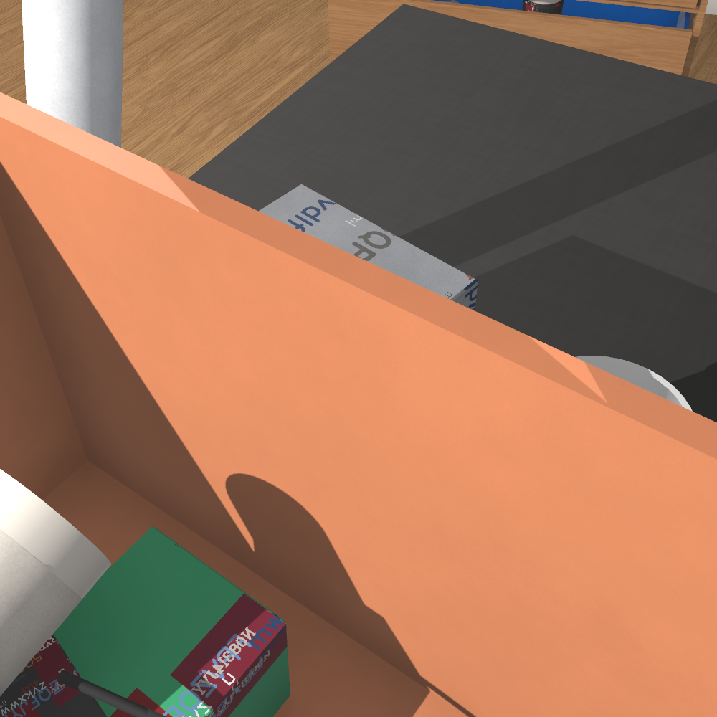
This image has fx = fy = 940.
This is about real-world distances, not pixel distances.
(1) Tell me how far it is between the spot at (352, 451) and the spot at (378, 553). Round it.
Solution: 6 centimetres.
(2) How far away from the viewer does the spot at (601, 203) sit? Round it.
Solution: 66 centimetres.
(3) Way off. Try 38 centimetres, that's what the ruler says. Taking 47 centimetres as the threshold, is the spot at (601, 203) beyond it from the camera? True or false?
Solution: False.
